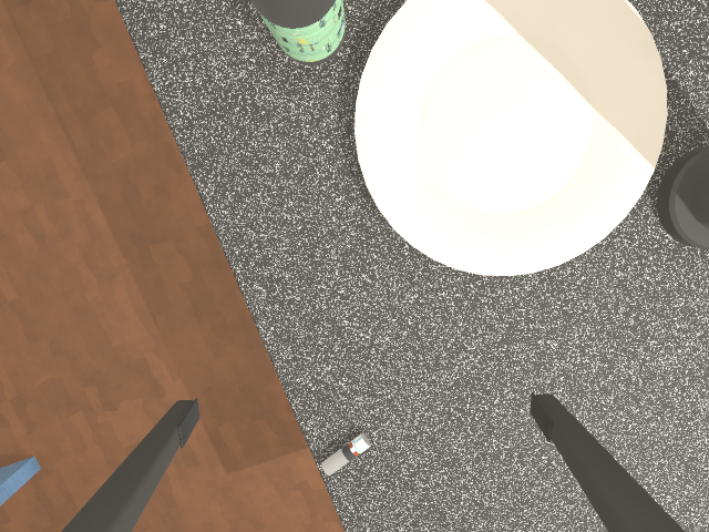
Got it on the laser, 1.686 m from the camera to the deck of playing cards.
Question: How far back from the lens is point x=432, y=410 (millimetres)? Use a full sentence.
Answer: The z-distance from the camera to point x=432, y=410 is 463 millimeters.

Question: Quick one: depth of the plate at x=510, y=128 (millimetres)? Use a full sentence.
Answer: The camera sees the plate at x=510, y=128 at a depth of 409 millimeters.

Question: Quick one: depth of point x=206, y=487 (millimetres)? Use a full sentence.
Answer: The distance from the camera to point x=206, y=487 is 1248 millimeters.

